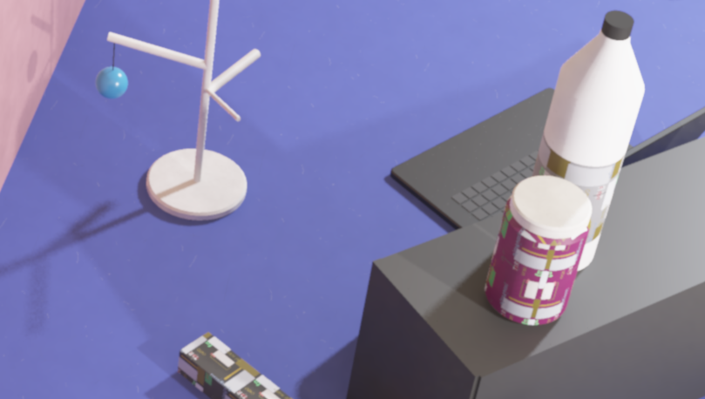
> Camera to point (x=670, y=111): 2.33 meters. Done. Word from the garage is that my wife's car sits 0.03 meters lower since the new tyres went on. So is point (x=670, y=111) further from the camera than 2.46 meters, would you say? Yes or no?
No
